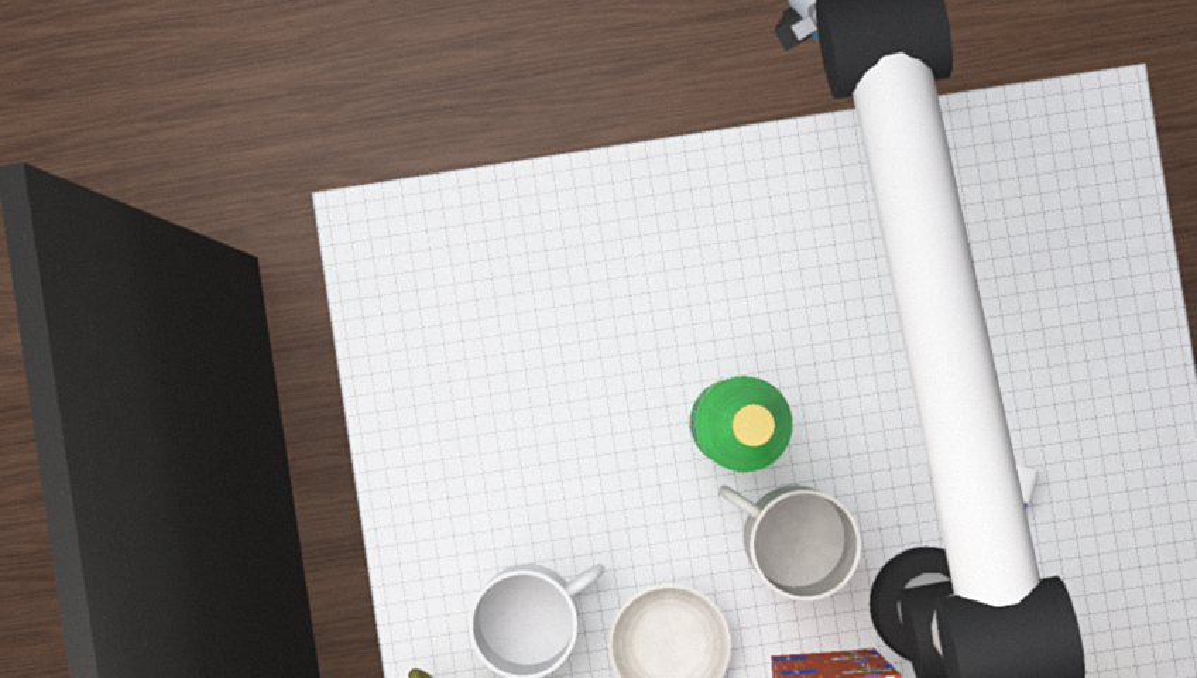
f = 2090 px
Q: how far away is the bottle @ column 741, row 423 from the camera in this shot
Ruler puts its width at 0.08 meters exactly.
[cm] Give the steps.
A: Physical span = 8.0 cm (from the question)
Opposite edges: (689, 423), (792, 423)
Span in the image = 792 - 689 = 103 px
Depth = focal length × physical span / span in the image = 2090 × 8.0 / 103 = 162.3 cm
